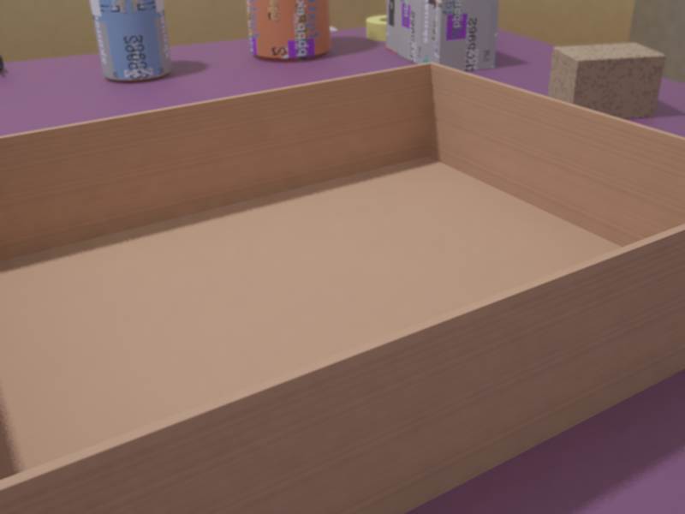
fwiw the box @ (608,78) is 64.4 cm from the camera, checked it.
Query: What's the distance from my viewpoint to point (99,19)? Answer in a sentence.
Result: The depth is 79.9 cm.
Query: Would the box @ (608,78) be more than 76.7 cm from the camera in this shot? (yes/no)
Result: No.
